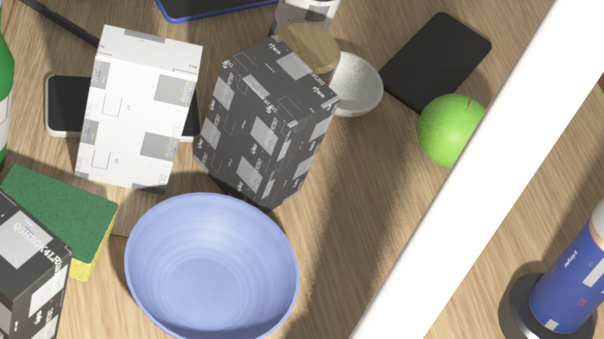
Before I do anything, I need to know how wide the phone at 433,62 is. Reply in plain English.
8 cm
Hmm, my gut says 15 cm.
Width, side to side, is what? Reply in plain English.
Something like 8 cm.
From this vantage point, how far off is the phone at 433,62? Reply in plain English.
Depth: 124 cm.
